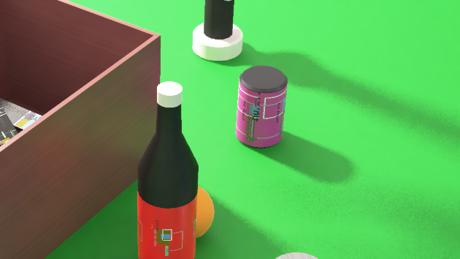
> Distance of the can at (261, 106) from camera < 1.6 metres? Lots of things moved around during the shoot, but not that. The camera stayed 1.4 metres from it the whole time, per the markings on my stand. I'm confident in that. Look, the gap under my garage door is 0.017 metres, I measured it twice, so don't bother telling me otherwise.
Yes.
